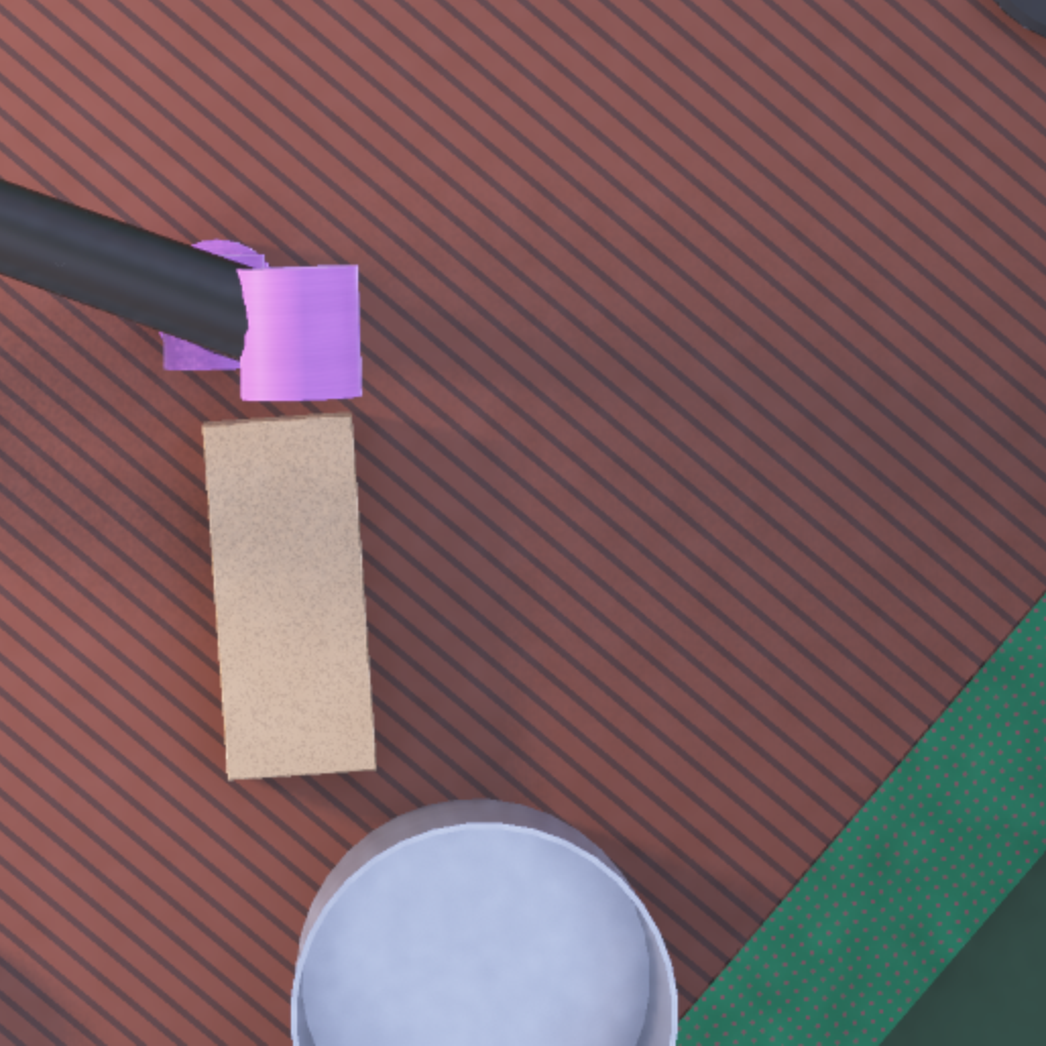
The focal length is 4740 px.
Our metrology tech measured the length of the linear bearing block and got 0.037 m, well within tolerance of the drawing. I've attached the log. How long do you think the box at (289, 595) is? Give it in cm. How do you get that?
Depth ≈ 250.5 cm
Opposite edges: (277, 418), (302, 774)
Size in pixels = √((302 − 277)² + (774 − 418)²) = 357 px
Real size = depth × size in pixels / focal length = 250.5 × 357 / 4740 = 18.9 cm
